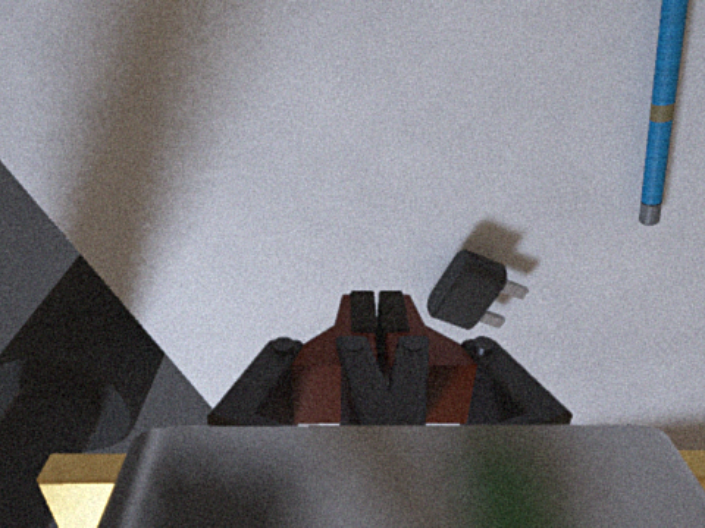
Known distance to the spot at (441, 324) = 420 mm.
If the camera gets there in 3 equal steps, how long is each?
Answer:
Going by the figure you gave, it's 140 mm.
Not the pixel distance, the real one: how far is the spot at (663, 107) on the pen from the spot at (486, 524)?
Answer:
Straight line: 306 mm.
